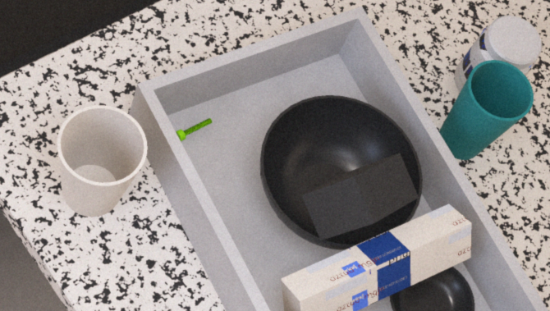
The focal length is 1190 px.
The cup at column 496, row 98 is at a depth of 1249 millimeters.
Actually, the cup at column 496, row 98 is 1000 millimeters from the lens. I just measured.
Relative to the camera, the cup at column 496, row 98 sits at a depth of 1000 millimeters.
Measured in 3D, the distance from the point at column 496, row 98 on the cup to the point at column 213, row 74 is 241 millimeters.
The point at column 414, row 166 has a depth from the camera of 954 millimeters.
